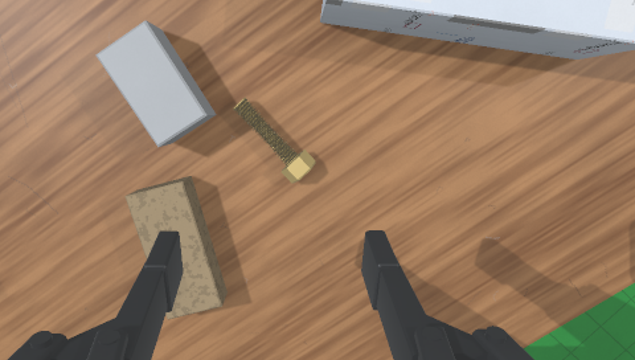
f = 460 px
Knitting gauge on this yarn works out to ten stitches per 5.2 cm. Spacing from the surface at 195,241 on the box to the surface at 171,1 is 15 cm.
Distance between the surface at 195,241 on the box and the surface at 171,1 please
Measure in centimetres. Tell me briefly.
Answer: Based on your figure, 15 centimetres.
